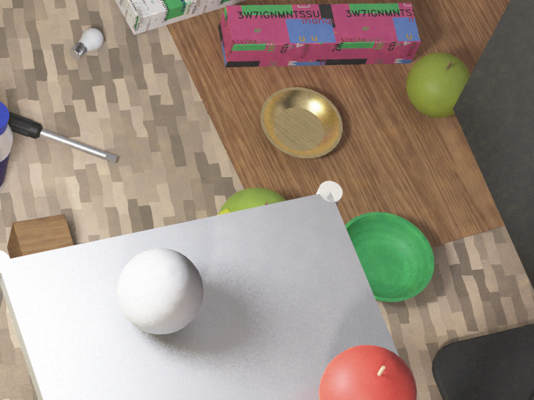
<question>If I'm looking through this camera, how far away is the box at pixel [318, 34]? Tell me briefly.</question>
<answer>1.97 m or so.</answer>
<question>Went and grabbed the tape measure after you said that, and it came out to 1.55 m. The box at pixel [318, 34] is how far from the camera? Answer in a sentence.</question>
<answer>The depth is 1.55 m.</answer>
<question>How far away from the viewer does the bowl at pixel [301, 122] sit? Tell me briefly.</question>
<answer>1.54 m from the camera.</answer>
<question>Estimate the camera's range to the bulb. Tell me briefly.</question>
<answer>1.52 m.</answer>
